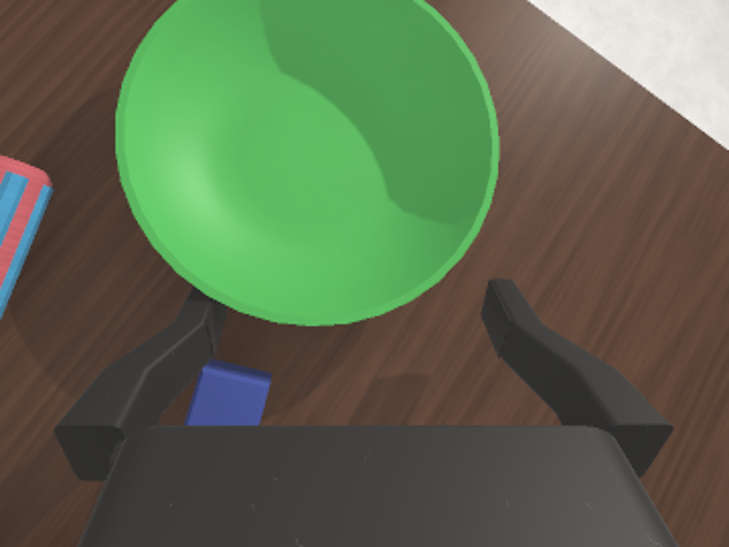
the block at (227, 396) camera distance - 15 centimetres
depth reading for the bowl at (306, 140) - 18 centimetres
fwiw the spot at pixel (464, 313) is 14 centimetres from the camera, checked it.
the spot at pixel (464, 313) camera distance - 14 centimetres
